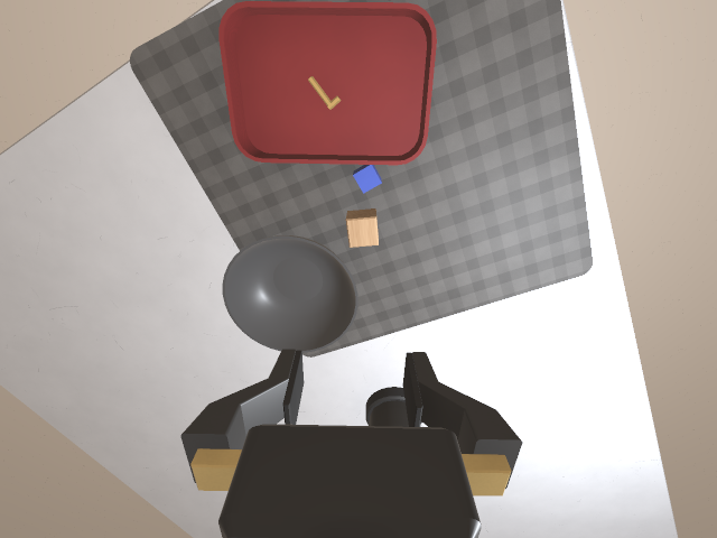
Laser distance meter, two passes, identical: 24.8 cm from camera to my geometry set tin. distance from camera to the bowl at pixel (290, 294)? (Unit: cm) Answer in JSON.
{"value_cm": 46.7}
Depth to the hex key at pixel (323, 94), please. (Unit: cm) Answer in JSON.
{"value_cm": 35.6}
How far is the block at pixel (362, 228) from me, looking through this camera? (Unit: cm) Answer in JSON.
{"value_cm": 39.1}
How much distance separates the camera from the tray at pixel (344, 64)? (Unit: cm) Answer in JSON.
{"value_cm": 34.8}
